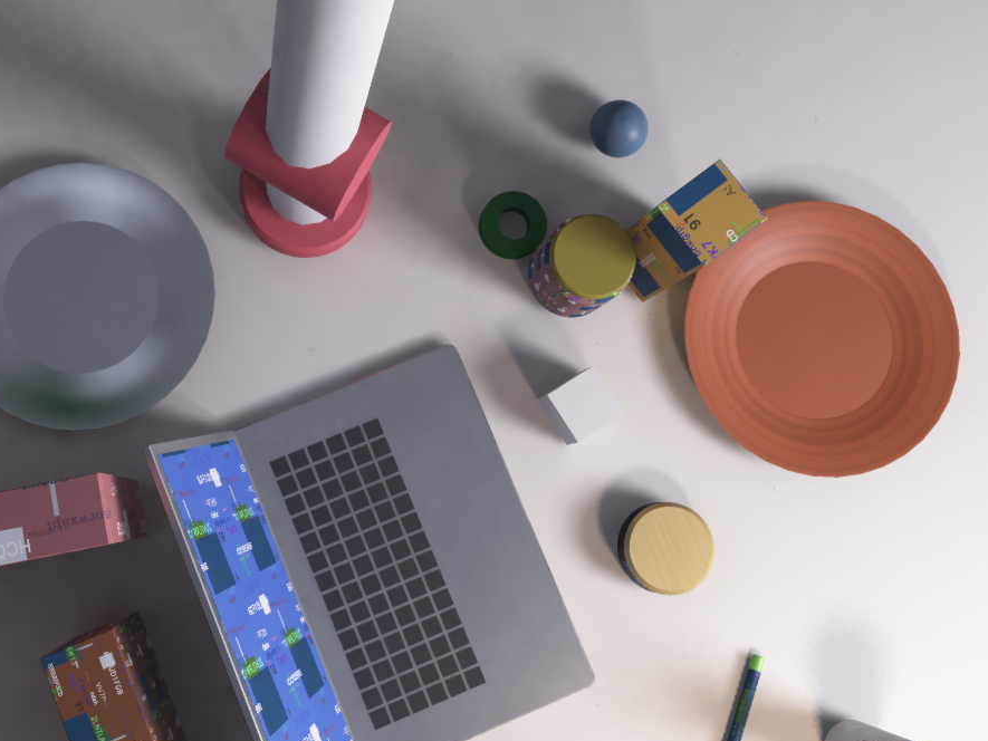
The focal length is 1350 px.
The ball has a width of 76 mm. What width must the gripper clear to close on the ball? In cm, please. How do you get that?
Actual span = 7.6 cm (given)
There's nothing to calculate: the width is 7.6 cm.
